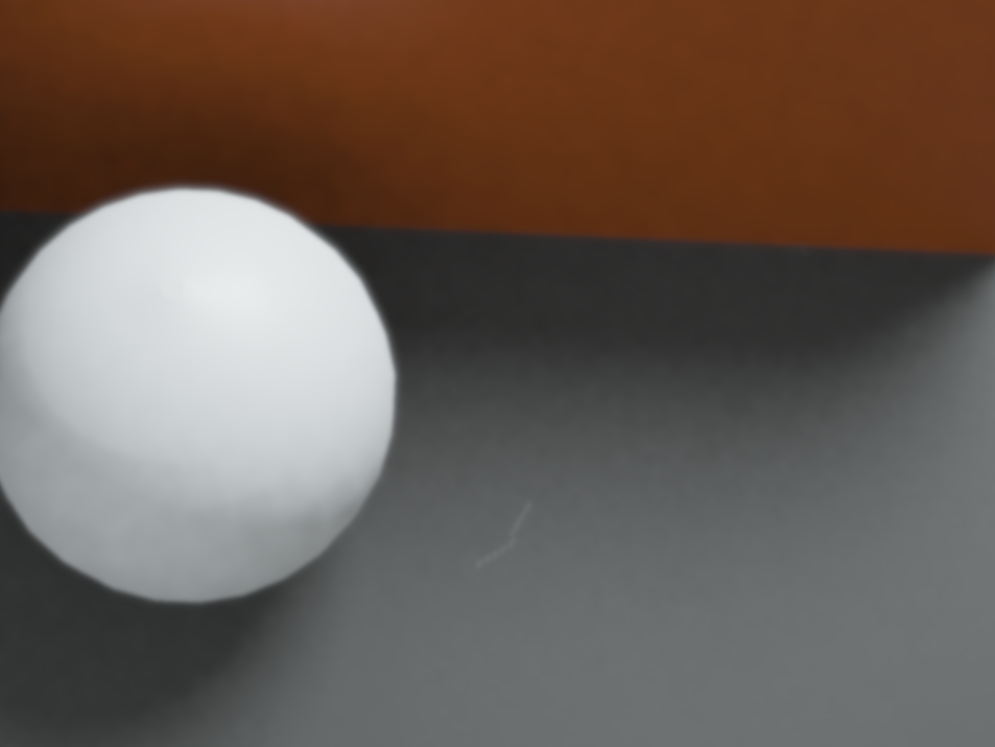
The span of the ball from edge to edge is 0.05 m.
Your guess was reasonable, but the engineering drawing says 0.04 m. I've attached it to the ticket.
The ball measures 0.04 m across.
